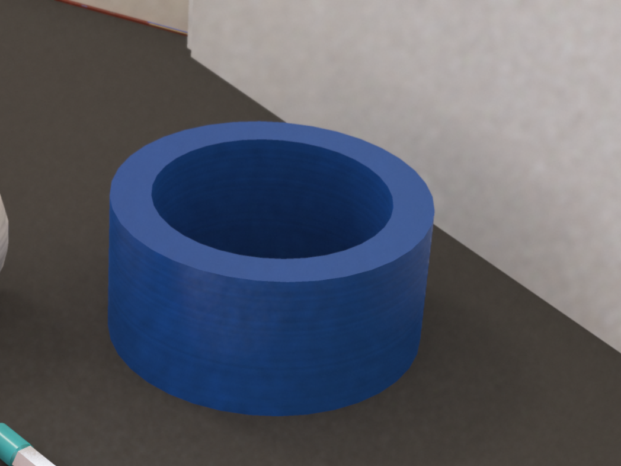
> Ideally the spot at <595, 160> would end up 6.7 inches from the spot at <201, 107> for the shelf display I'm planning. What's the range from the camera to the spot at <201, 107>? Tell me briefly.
30.1 inches or so.
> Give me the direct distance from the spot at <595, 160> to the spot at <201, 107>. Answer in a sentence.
It's about 7.9 inches.
